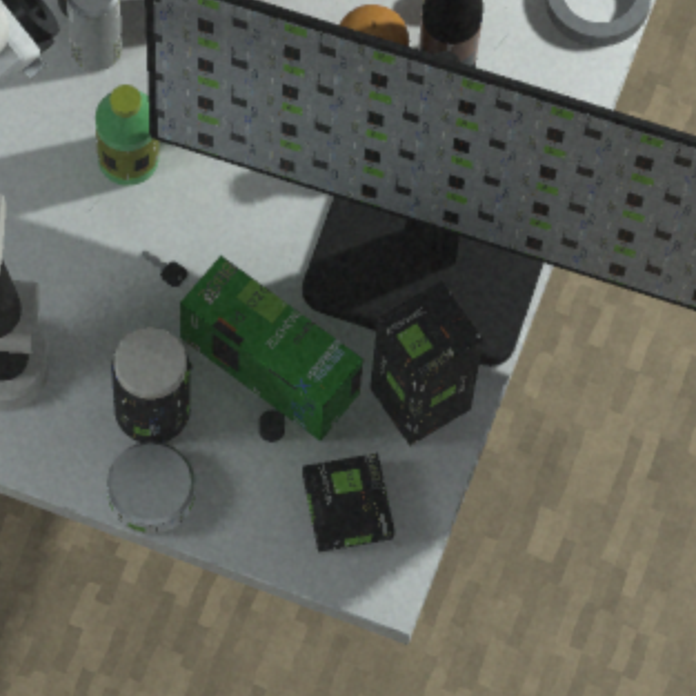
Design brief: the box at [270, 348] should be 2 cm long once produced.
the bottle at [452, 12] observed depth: 379 cm
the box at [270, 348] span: 19 cm
